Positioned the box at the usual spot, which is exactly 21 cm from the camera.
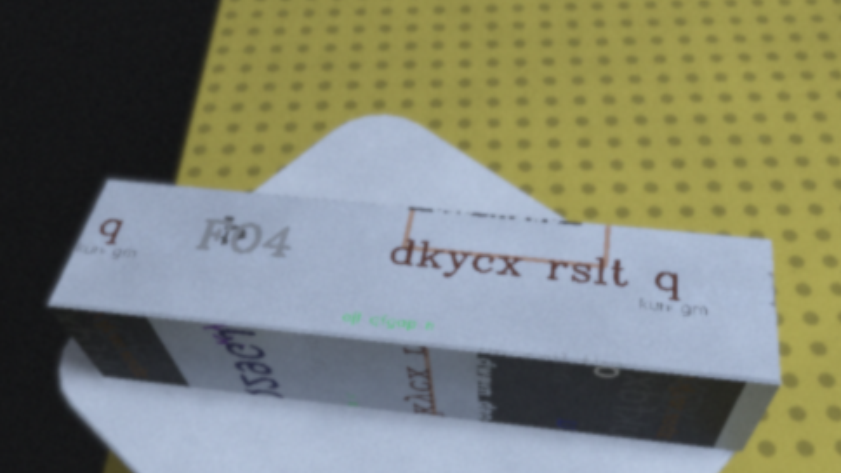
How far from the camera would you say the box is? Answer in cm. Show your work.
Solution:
Distance from the camera ≈ 21.0 cm (from the question)
There's nothing to calculate: the depth is 21.0 cm.
